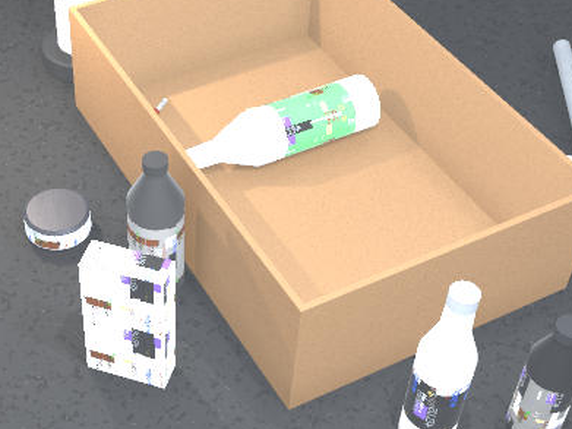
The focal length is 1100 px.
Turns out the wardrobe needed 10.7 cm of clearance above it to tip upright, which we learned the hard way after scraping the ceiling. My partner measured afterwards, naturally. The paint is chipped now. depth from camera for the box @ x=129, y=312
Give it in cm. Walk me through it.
Real span ≈ 10.1 cm
Edges: (84, 314), (174, 314)
Span in the image = 174 − 84 = 90 px
Distance from the camera = focal length × real span ÷ span in the image = 1100 × 10.1 ÷ 90 = 123.4 cm
